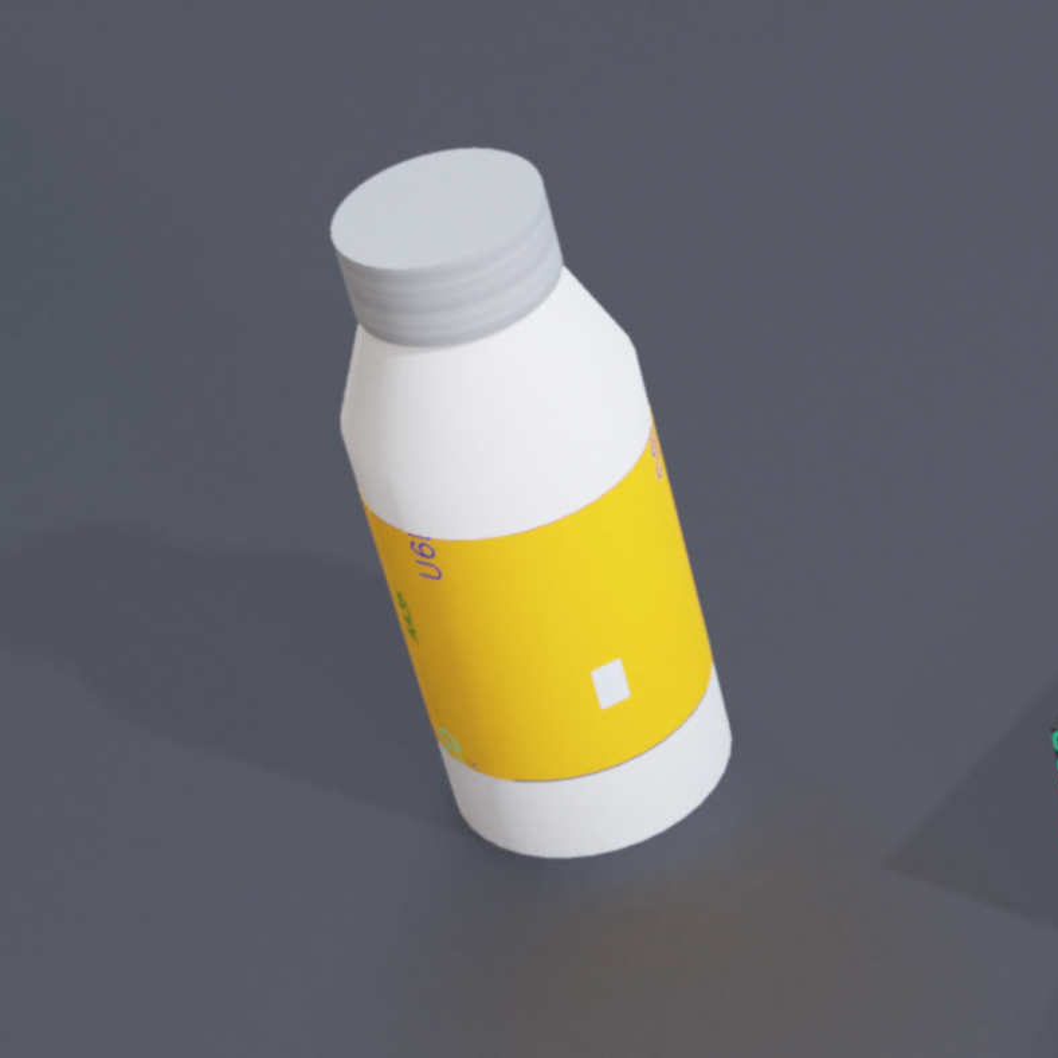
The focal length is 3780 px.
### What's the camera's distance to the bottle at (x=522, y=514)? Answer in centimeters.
The depth is 52.5 cm.

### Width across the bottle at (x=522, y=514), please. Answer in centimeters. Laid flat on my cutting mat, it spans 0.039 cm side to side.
0.039 cm can't be right. It looks like about 4.3 cm.

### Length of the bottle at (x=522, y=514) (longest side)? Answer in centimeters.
Roughly 10.8 cm.

